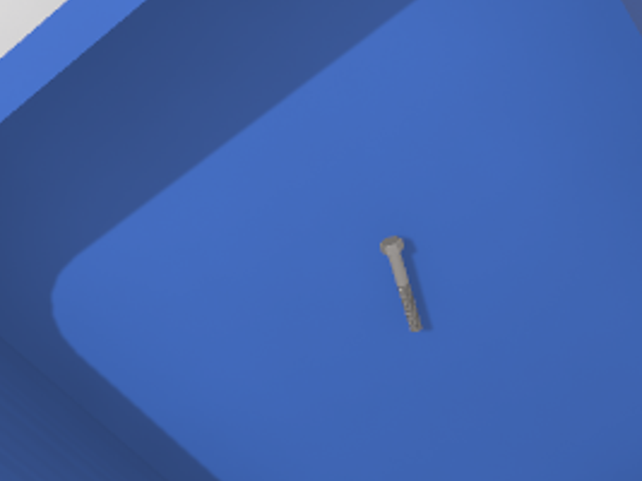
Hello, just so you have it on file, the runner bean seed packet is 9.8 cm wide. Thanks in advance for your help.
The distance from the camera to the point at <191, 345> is 23.1 cm.
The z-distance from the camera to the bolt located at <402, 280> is 21.6 cm.
